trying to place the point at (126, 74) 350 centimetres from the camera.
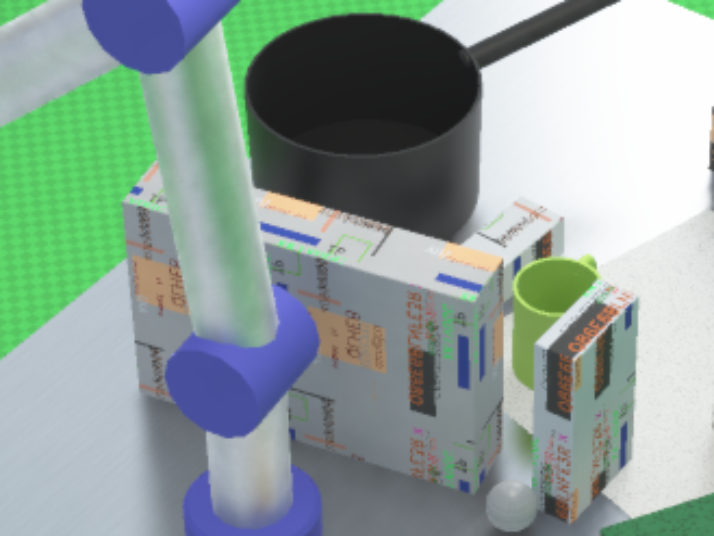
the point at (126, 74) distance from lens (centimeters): 446
